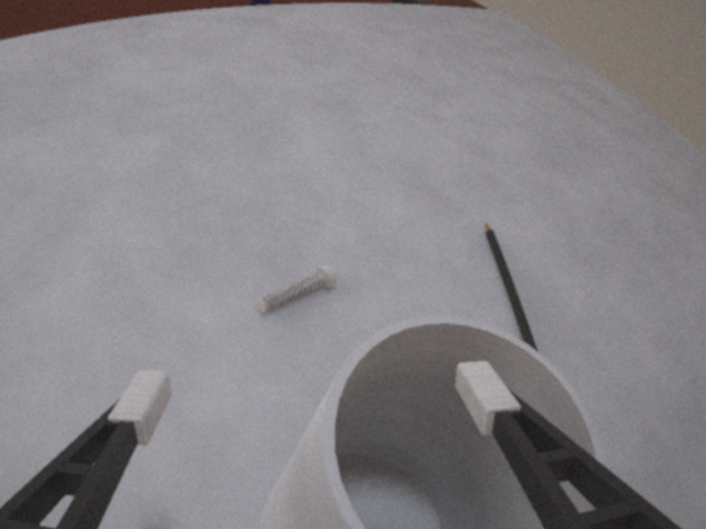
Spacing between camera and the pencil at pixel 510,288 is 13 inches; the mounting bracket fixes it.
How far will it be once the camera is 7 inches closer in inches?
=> 6
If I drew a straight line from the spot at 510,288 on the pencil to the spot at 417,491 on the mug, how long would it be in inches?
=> 6.4
